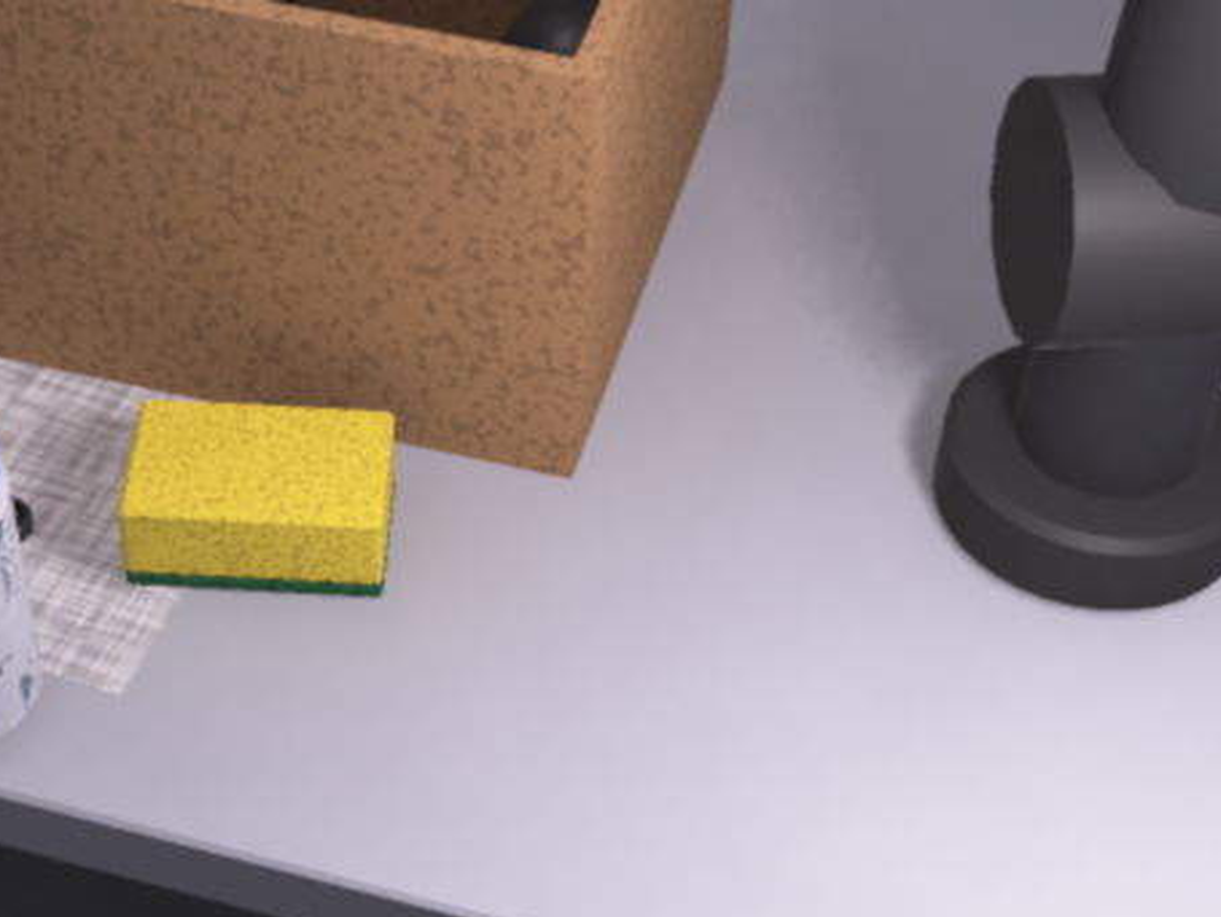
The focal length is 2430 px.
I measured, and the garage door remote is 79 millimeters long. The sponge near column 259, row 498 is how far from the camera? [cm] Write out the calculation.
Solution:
Physical size: about 9.0 cm
Edges: (122, 491), (391, 505)
Size in pixels = sqrt((391 - 122)^2 + (505 - 491)^2) = 269 px
Distance from the camera = focal length * physical size / size in pixels = 2430 * 9.0 / 269 = 81.3 cm
